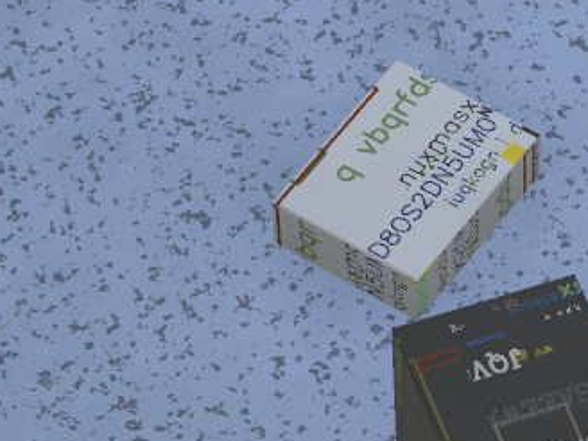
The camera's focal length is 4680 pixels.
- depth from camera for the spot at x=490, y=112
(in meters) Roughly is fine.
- 1.9 m
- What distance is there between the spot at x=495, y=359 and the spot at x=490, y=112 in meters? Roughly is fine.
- 0.3 m
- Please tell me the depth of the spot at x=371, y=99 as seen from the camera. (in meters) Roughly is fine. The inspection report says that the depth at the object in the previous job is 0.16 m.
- 1.9 m
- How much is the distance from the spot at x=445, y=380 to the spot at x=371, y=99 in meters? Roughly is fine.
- 0.3 m
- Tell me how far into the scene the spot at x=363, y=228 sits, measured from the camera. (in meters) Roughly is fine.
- 1.9 m
